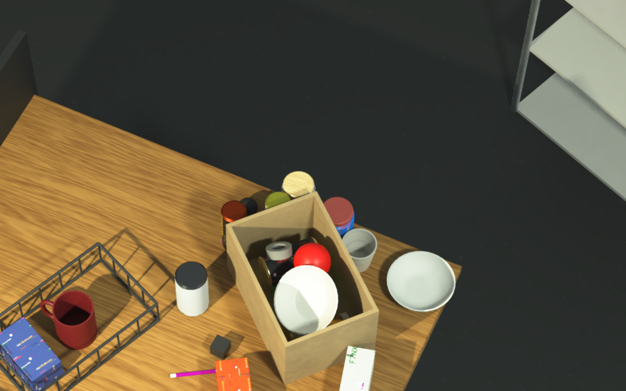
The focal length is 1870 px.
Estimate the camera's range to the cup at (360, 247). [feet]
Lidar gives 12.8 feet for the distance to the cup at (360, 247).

12.8 feet

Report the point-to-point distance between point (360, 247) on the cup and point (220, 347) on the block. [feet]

1.2 feet

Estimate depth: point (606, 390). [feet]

14.8 feet

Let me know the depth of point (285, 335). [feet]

12.2 feet

